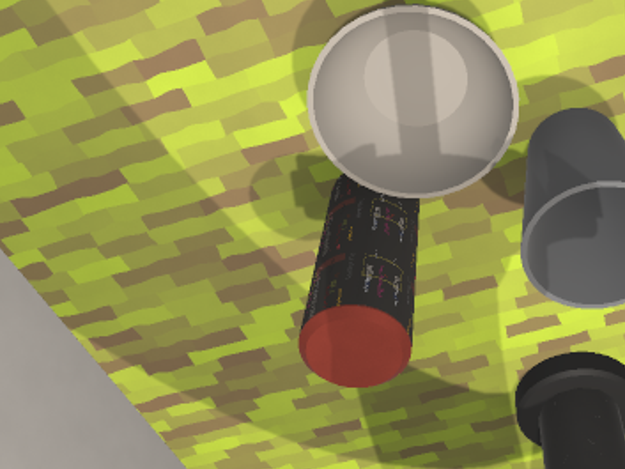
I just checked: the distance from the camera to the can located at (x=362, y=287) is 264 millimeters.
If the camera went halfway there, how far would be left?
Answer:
132 millimeters.
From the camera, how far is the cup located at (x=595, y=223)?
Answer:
302 millimeters.
